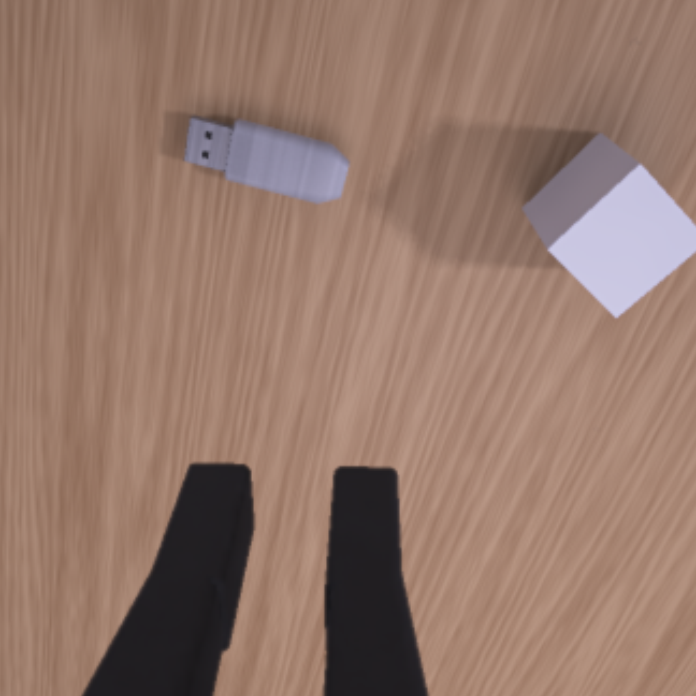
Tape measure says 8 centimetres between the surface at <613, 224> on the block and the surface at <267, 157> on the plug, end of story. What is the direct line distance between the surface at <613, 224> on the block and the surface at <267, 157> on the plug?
8 centimetres.
